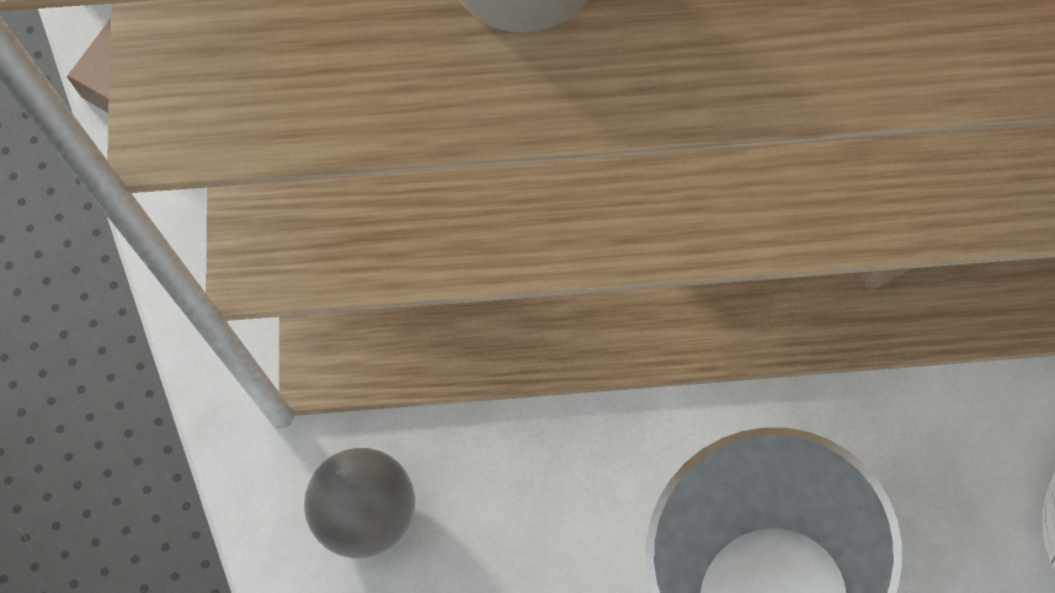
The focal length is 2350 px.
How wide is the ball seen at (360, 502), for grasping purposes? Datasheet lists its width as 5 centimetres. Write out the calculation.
True span = 5.0 cm (as stated)
Answer: 5.0 cm
